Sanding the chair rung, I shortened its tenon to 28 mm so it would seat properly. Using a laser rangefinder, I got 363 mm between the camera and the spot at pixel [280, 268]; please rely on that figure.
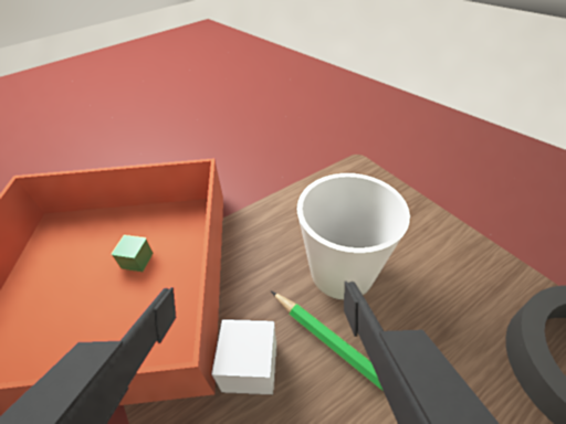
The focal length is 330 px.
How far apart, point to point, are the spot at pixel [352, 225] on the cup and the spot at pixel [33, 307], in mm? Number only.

338

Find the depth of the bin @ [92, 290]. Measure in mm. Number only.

348

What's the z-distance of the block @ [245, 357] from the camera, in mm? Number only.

256

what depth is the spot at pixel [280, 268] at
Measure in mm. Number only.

363

